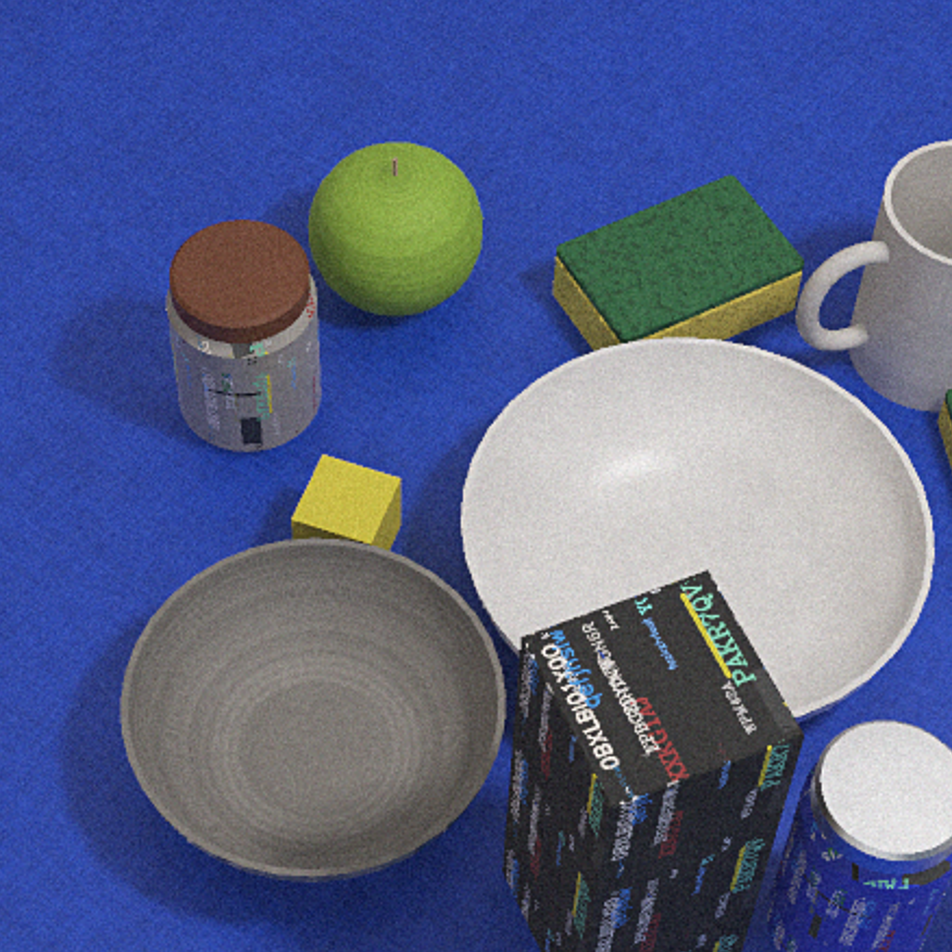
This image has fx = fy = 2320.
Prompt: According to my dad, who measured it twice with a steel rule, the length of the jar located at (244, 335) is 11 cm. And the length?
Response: It's 11 cm long.

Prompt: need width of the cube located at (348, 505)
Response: 4.4 cm

